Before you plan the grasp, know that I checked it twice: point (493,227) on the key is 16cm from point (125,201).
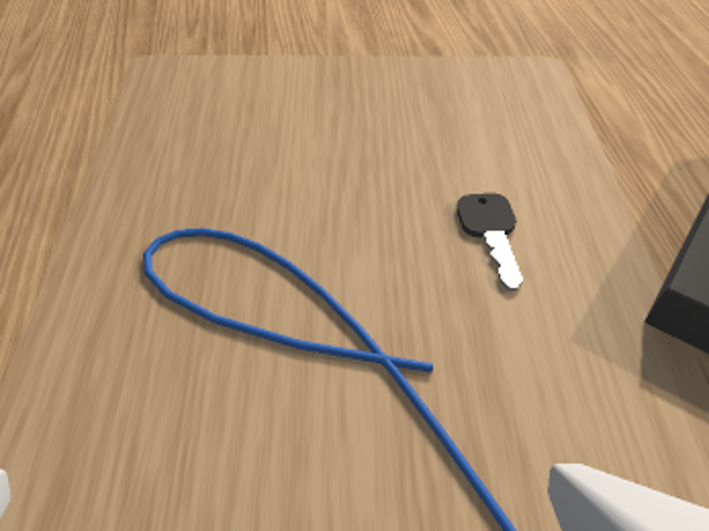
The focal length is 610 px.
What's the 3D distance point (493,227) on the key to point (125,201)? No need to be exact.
16cm
